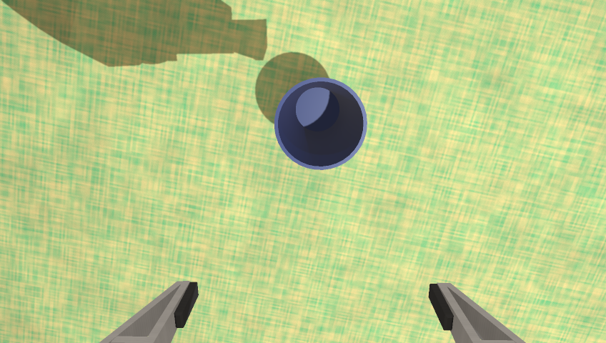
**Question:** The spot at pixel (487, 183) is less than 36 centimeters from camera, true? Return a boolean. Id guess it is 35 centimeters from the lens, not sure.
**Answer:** false

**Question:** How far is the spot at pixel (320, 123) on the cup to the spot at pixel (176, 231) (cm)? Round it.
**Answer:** 21 centimeters

